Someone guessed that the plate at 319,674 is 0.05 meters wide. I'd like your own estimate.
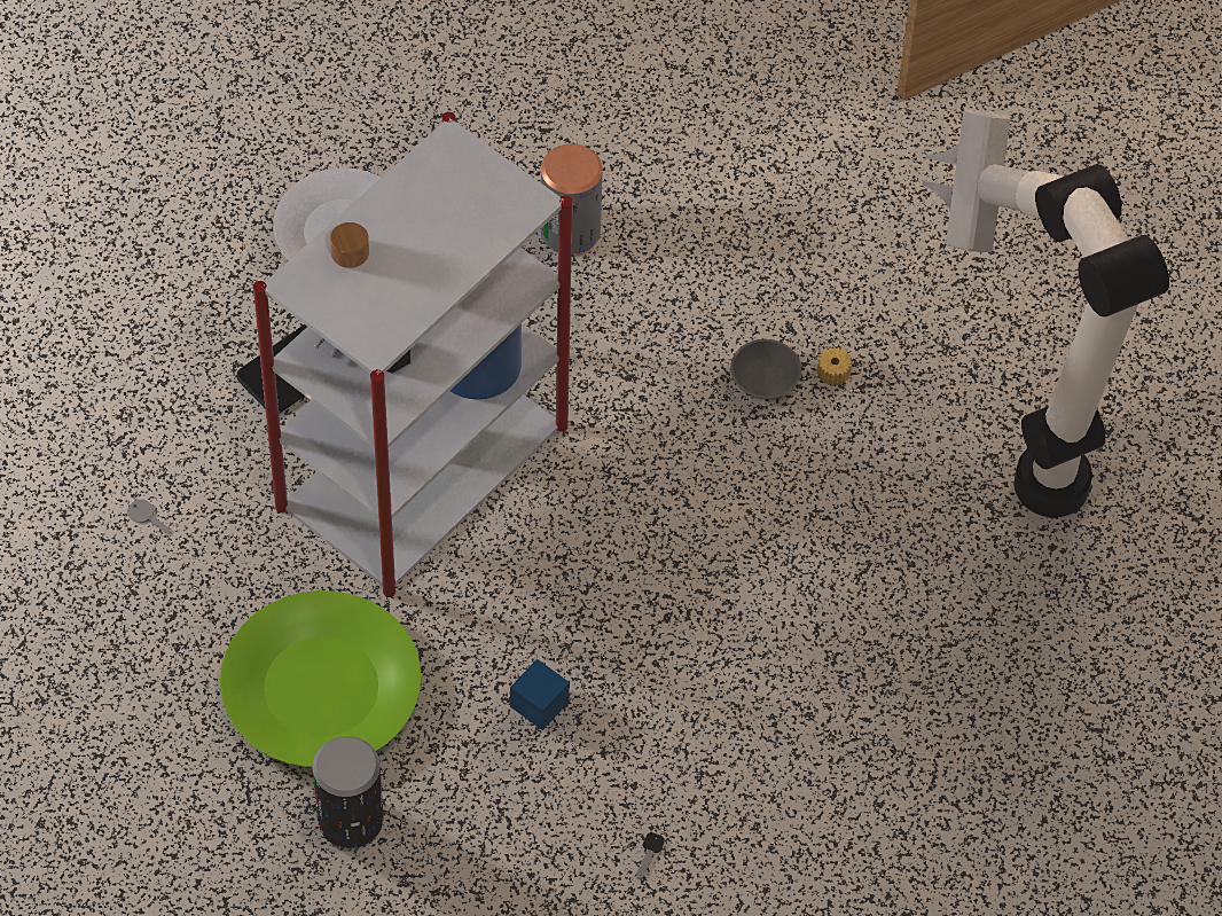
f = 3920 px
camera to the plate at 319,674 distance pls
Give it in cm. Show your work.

True span ≈ 20.4 cm
Opposite edges: (222, 700), (417, 651)
Span in pixels = √((417 − 222)² + (700 − 651)²) = 201 px
Distance = focal length × true span ÷ span in pixels = 3920 × 20.4 ÷ 201 = 397.9 cm
